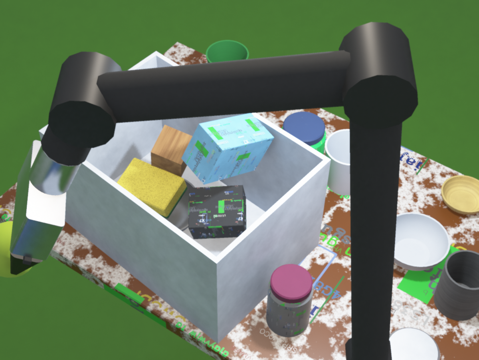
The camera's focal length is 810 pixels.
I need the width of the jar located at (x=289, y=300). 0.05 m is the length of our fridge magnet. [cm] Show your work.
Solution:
Depth ≈ 122.8 cm
Opposite edges: (267, 297), (311, 303)
Size in the image = √((311 - 267)² + (303 - 297)²) = 44 px
Physical size = depth · size in the image / focal length = 122.8 · 44 / 810 = 6.7 cm
